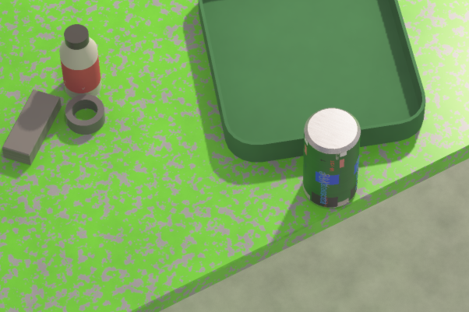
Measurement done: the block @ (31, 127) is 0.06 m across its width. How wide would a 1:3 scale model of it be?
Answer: 0.02 m.
